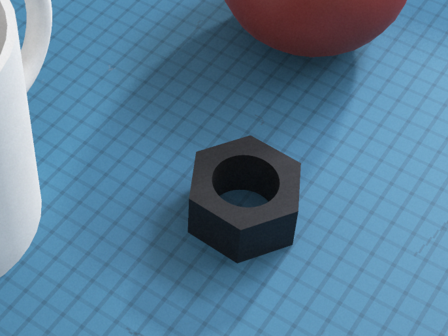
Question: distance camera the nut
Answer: about 14.4 inches

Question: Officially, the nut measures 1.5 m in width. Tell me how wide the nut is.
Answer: About 1.5 inches, going by the photo. Is 1.5 m a typo?

